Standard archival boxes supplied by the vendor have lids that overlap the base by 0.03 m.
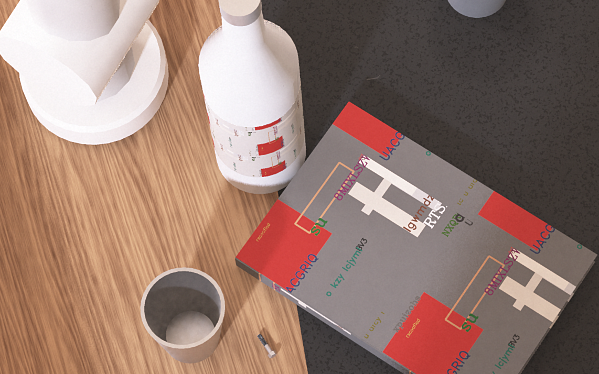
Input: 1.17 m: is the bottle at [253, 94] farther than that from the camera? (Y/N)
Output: Y
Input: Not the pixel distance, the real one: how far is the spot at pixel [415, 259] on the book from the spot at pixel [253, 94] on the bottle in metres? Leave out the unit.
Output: 0.23
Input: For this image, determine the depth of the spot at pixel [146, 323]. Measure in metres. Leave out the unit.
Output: 1.59
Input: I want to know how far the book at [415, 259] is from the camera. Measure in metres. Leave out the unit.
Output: 1.67
